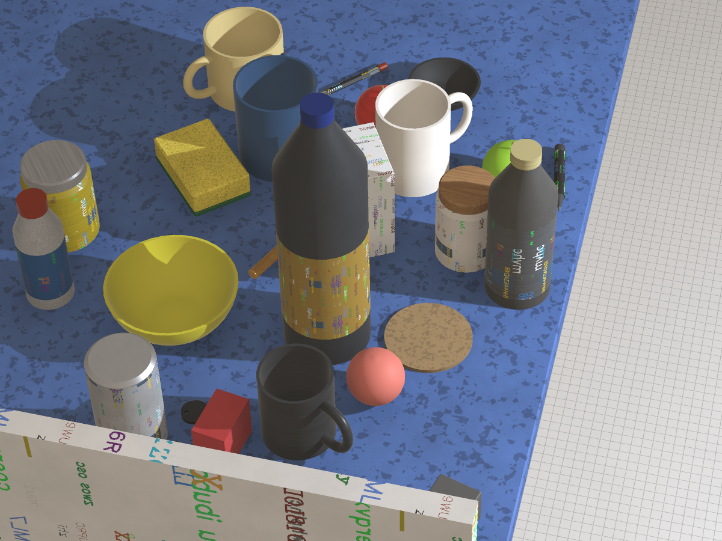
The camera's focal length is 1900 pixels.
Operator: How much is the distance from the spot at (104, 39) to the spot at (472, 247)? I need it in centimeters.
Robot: approx. 56 cm
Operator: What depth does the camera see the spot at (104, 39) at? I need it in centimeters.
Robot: approx. 221 cm
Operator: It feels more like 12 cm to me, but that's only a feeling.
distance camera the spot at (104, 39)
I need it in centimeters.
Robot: approx. 221 cm
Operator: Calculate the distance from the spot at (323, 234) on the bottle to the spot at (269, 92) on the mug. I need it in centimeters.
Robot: approx. 37 cm
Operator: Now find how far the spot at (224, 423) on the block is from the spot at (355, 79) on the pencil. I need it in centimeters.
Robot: approx. 54 cm
